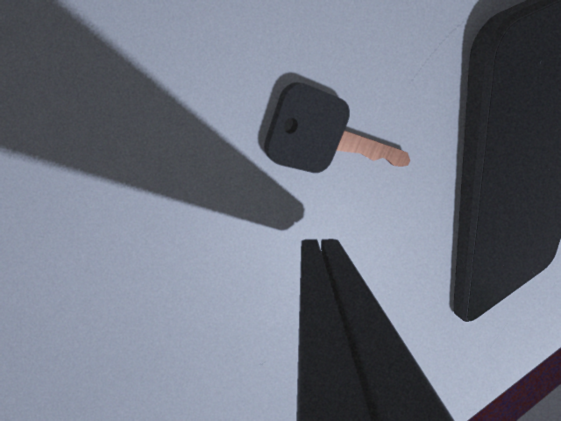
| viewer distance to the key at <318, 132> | 0.088 meters |
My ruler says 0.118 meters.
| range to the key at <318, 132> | 0.118 meters |
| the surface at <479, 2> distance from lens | 0.129 meters |
